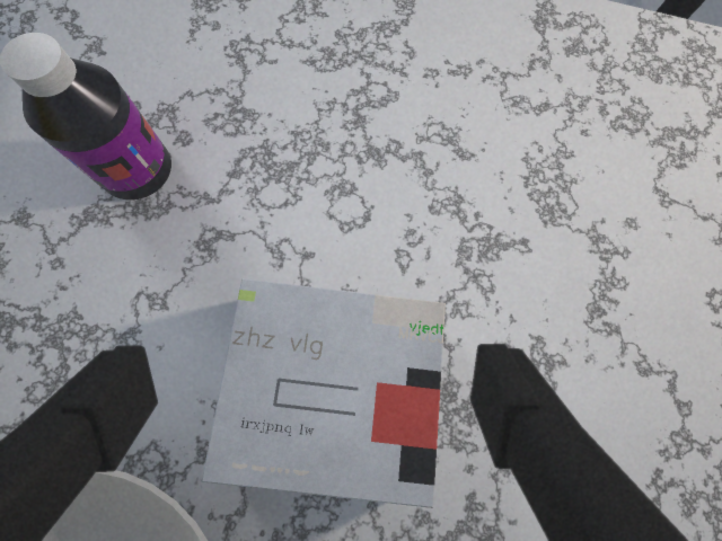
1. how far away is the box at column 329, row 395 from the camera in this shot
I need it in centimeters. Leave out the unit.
23.8
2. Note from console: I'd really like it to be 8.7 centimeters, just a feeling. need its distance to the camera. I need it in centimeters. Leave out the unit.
23.8
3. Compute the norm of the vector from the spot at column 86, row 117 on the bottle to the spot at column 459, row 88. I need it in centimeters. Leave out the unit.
28.1
